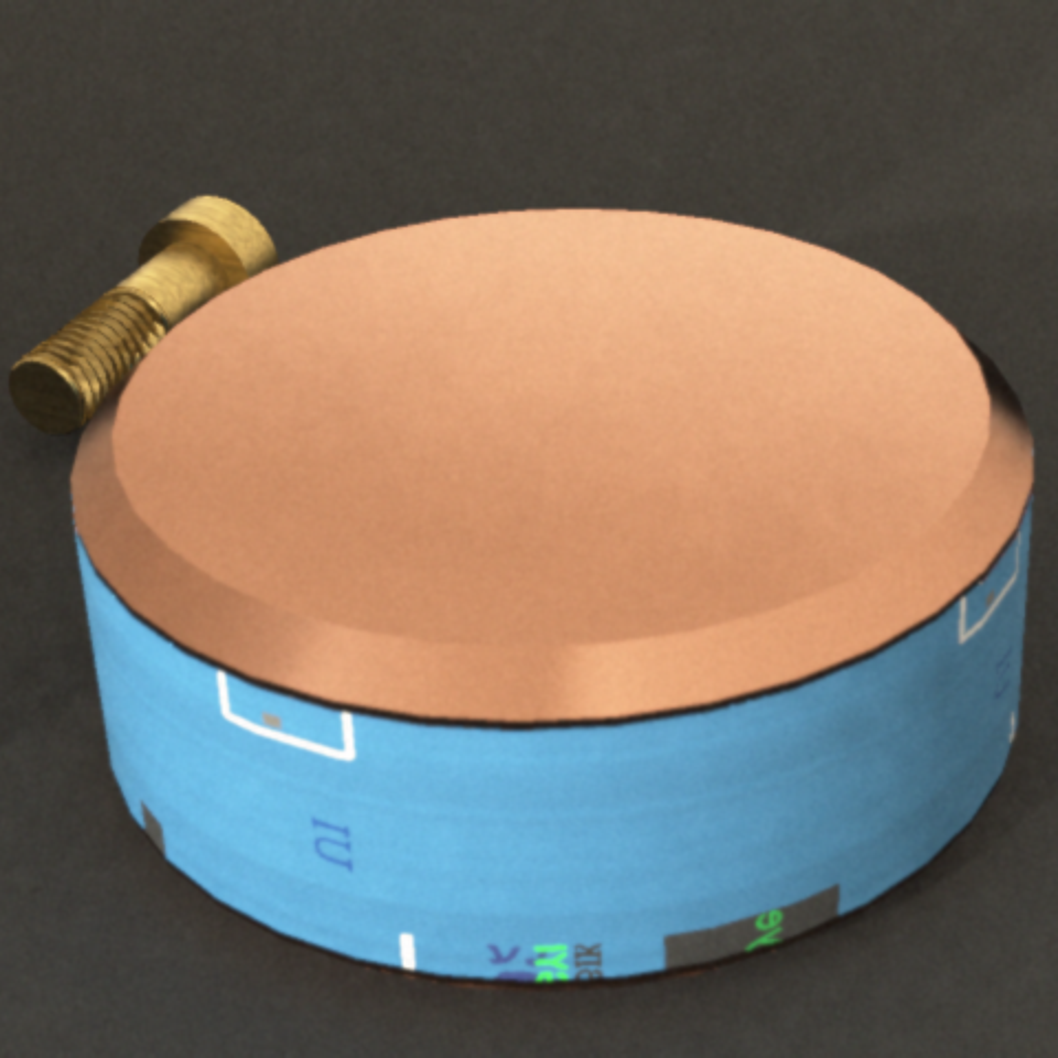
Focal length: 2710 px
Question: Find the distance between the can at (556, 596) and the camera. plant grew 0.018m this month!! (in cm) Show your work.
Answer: Actual size ≈ 7.9 cm
Edges: (87, 600), (1023, 600)
Size in pixels = 1023 - 87 = 936 px
Distance from the camera = focal length × actual size / size in pixels = 2710 × 7.9 / 936 = 22.9 cm
